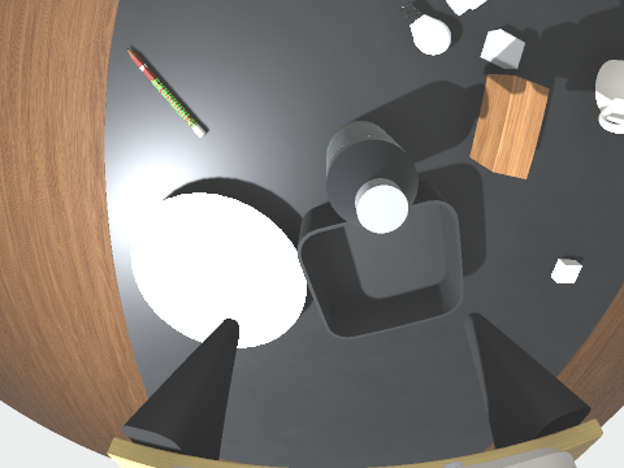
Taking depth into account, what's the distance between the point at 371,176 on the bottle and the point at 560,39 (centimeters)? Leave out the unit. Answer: 28.9
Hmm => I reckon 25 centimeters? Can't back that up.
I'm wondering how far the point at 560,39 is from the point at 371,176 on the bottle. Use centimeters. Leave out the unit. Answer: 28.9
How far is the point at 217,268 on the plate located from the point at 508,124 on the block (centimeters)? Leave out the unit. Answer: 34.1
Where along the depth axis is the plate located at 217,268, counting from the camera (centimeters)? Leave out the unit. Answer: 37.2
